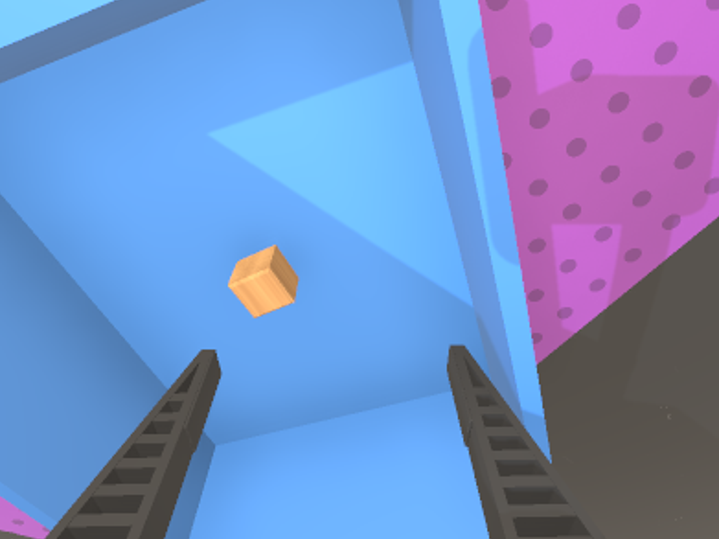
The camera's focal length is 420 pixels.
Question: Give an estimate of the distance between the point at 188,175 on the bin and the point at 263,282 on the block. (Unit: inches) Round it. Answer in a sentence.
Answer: A straight line from the point at 188,175 on the bin to the point at 263,282 on the block would be 2 inches long.

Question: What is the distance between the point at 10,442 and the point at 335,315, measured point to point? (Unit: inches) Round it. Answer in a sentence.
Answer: The point at 10,442 and the point at 335,315 are 5 inches apart.

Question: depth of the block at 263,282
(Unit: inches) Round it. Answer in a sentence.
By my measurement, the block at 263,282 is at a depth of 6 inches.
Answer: The block at 263,282 is at a depth of 6 inches.

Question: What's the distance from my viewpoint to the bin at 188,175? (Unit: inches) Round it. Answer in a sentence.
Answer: Measured from the camera, the bin at 188,175 is 6 inches away.

